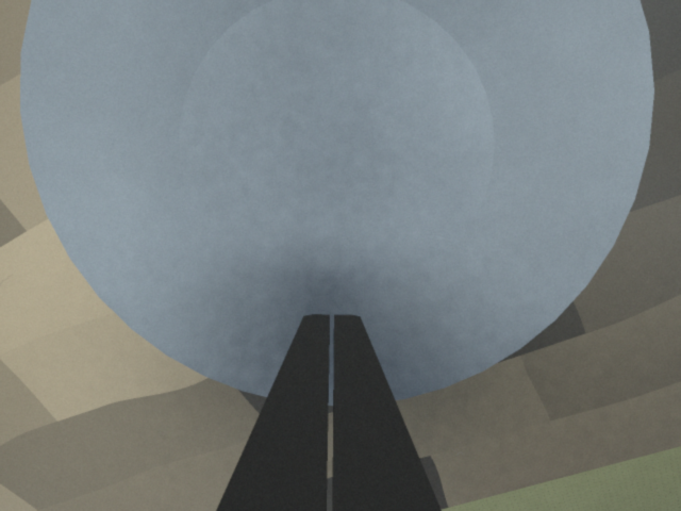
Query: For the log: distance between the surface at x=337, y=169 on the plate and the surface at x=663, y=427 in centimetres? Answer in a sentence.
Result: My estimate is 19.7 cm.
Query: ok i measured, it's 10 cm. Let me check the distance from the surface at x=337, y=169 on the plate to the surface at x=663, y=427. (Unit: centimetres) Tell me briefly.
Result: From what you told me, 10 cm.
